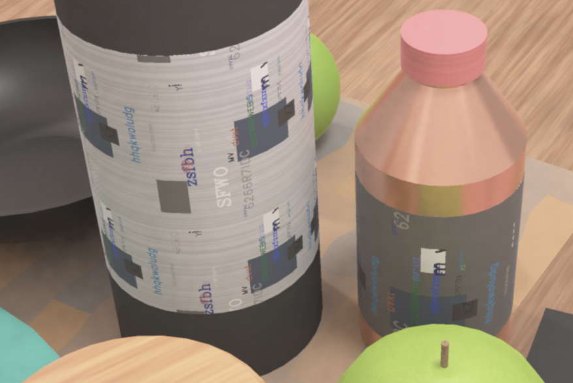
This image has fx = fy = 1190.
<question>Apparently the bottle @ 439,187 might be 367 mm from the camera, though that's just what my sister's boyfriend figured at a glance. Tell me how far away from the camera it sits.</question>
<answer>415 mm.</answer>
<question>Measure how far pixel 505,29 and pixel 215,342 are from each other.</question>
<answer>308 mm.</answer>
